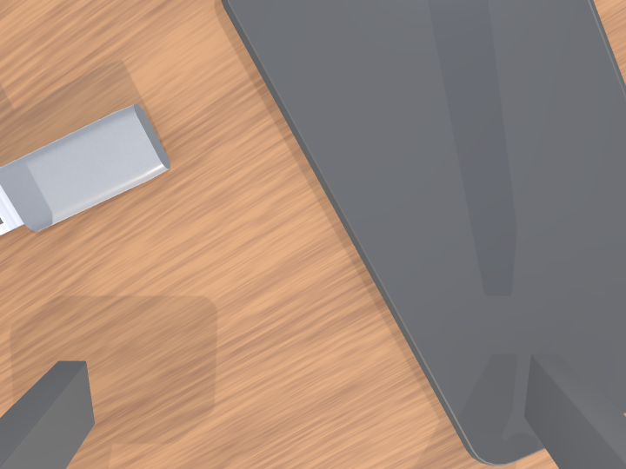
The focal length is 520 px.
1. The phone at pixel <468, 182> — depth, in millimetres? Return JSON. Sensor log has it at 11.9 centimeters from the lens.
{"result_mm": 119}
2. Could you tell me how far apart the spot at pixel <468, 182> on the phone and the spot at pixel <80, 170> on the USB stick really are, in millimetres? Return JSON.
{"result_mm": 90}
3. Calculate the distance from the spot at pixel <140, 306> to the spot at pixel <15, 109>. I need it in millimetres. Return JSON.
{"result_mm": 56}
